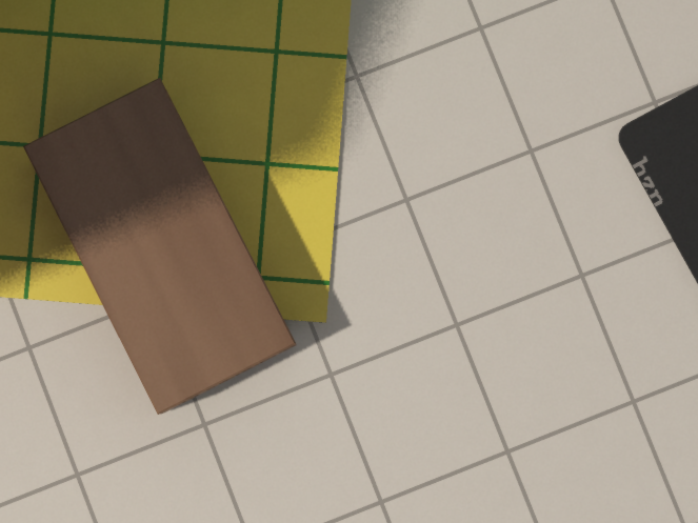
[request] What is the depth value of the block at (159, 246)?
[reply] ~0.287m
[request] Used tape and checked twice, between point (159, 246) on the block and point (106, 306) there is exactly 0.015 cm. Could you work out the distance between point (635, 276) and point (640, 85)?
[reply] ~0.038m
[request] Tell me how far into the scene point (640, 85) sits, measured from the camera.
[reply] ~0.308m
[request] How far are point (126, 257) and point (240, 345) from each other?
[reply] ~0.027m
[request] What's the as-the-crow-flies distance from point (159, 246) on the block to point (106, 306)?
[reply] 0.015 cm can't be right. It looks like about 0.015m.
